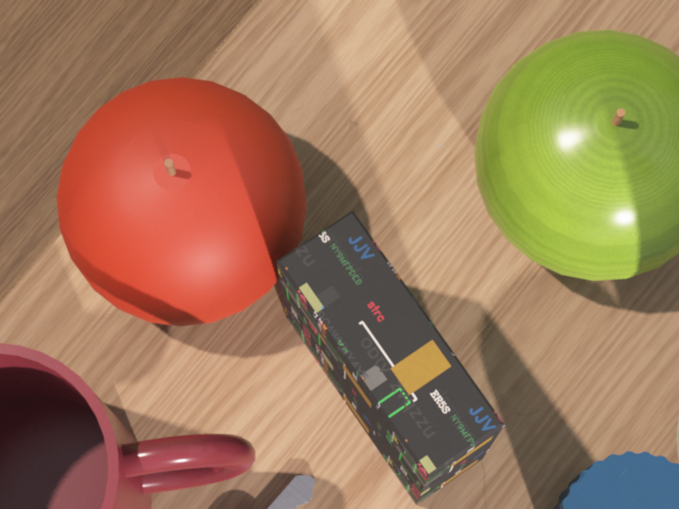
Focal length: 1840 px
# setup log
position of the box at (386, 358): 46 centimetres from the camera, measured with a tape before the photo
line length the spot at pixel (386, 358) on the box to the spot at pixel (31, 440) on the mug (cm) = 12.6
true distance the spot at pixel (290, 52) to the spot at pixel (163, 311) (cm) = 10.2
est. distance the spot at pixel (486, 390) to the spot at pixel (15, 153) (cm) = 63.2
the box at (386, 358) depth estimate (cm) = 46
